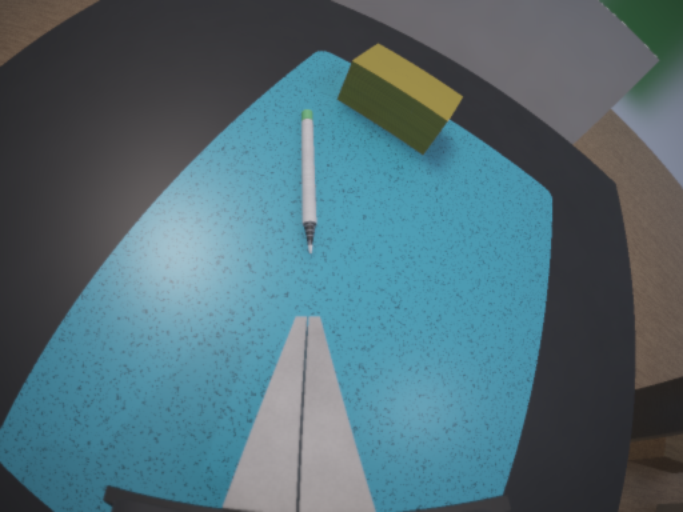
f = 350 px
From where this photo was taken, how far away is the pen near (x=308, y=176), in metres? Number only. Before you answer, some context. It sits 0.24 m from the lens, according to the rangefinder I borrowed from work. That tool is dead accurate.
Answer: 0.24
